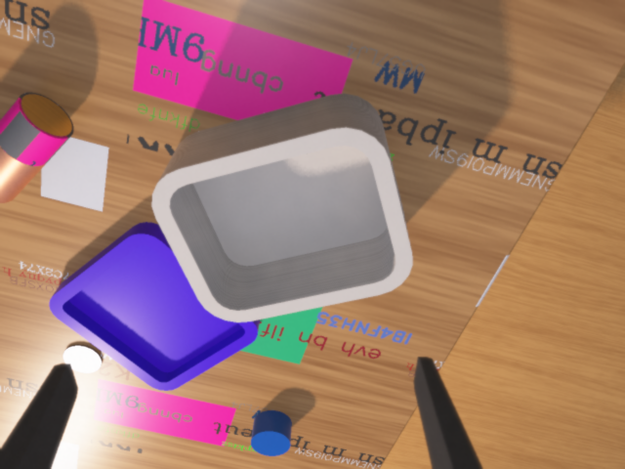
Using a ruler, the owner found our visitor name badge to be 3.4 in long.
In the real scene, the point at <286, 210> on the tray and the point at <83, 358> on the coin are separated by 7 in, point to point.
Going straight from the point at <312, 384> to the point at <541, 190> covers 7 in.
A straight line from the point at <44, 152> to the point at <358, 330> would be 8 in long.
